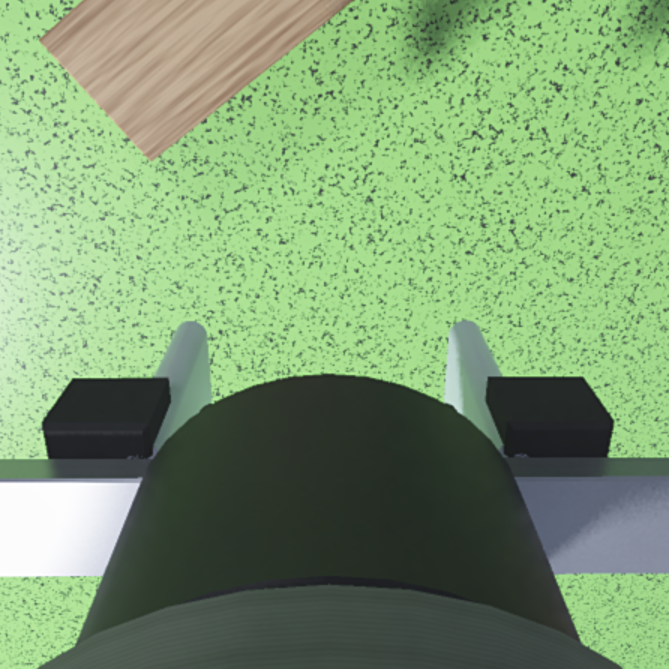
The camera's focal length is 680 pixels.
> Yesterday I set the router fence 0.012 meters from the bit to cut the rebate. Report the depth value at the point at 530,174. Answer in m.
approximately 0.241 meters
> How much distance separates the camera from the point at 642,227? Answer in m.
approximately 0.258 meters
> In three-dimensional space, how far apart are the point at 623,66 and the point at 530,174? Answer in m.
approximately 0.045 meters
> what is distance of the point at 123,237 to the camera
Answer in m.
approximately 0.237 meters
